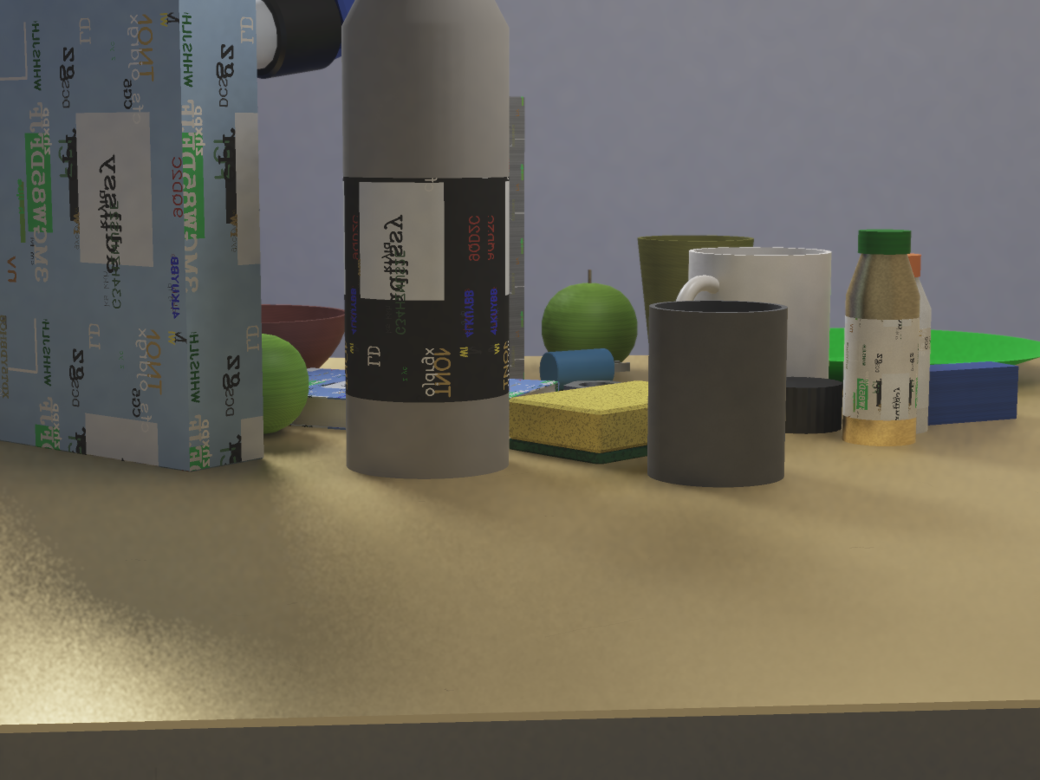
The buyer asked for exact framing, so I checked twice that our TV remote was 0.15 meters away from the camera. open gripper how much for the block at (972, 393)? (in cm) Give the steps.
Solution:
Distance: about 113.5 cm
Edges: (970, 362), (974, 421)
Span in pixels = sqrt((974 - 970)^2 + (421 - 362)^2) = 59 px
Focal length: about 1820 px
True span = distance * span in pixels / focal length = 113.5 * 59 / 1820 = 3.7 cm
